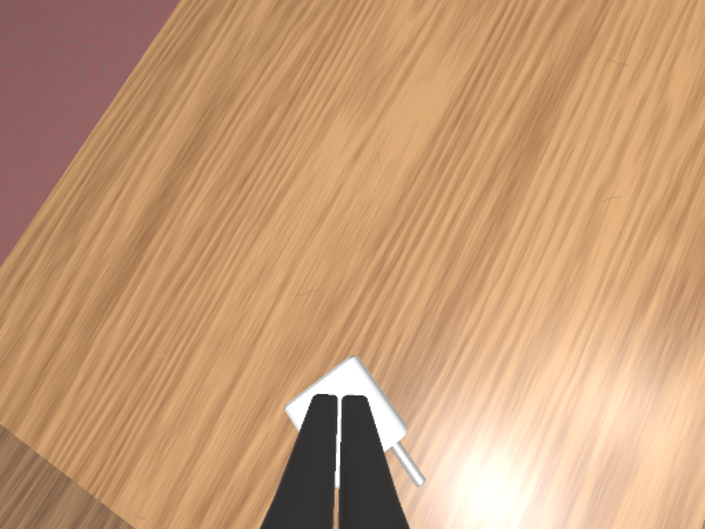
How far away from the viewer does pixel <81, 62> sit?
126.9 cm.
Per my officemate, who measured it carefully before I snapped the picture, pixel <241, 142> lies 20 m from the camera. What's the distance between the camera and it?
I think there's been a mix-up: it looks like 20.1 cm, not 20 m.
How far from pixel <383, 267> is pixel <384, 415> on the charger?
6.2 cm.
